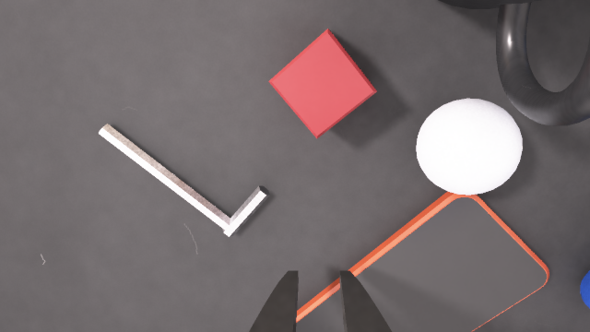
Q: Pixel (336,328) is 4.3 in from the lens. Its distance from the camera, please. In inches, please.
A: 4.3
